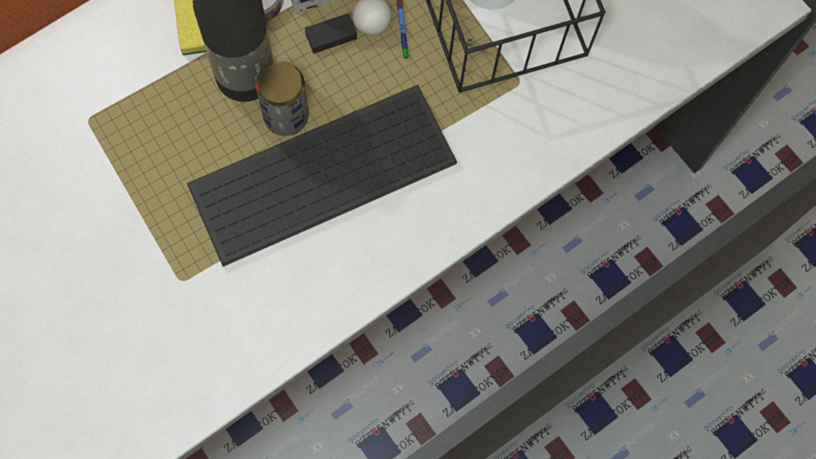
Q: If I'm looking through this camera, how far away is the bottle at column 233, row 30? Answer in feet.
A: 5 feet or so.
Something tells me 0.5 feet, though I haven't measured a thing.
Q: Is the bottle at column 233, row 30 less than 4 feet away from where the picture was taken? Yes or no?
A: No.
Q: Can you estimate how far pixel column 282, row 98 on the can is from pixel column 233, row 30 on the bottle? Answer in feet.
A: It comes to 0.4 feet.
